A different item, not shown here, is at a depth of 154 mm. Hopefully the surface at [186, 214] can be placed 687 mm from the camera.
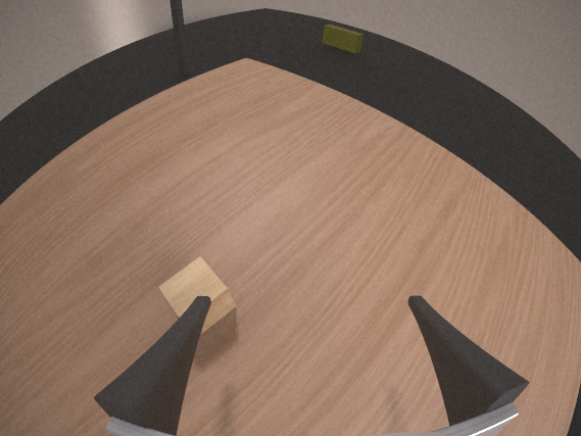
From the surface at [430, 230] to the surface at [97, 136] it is 426 mm.
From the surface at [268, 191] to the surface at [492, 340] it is 245 mm.
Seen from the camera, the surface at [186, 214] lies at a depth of 213 mm.
